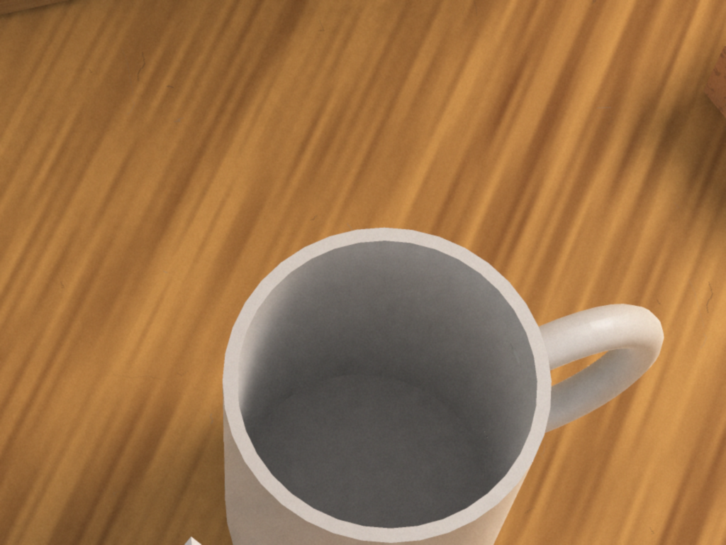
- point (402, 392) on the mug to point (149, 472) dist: 6.7 cm
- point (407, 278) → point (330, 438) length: 7.6 cm
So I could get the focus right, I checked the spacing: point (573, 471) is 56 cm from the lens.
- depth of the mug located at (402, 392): 56.1 cm
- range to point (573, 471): 56 cm
